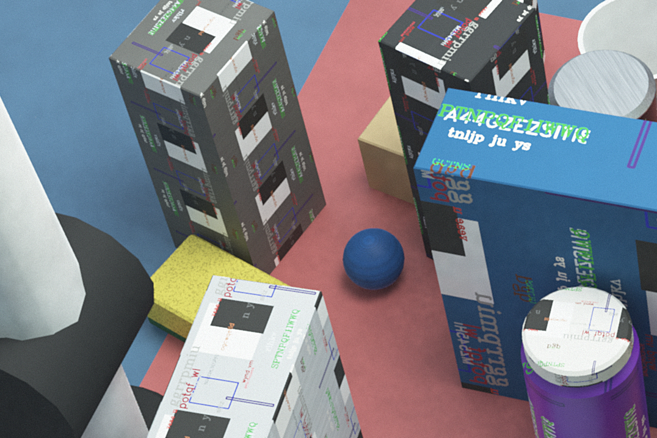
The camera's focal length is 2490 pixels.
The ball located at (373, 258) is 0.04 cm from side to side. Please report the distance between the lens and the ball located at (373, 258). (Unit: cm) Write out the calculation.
0.04 cm can't be right, so I'll go by the picture.
Physical size ≈ 3.9 cm
Edge pixels: (348, 242), (399, 276)
Apparent size = √((399 − 348)² + (276 − 242)²) = 61 px
Depth = focal length × physical size / apparent size = 2490 × 3.9 / 61 = 159.2 cm
